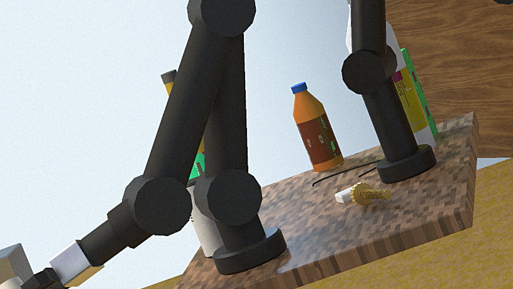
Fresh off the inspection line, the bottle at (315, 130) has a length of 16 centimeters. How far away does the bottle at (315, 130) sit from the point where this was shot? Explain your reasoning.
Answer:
True span ≈ 16.0 cm (given)
Edges: (297, 84), (330, 167)
Span in pixels = sqrt((330 - 297)^2 + (167 - 84)^2) = 89 px
Focal length ≈ 1860 px
Depth = focal length * true span / span in pixels = 1860 * 16.0 / 89 = 334.4 cm
